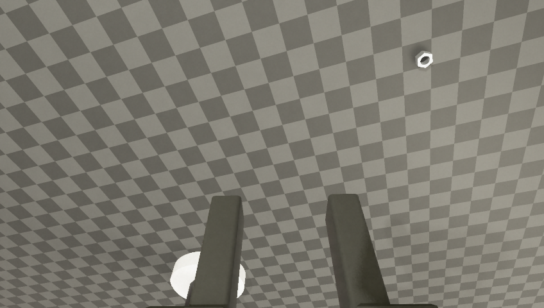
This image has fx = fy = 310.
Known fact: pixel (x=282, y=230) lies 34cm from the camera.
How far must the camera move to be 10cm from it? 24cm
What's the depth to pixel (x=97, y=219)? 33.6cm
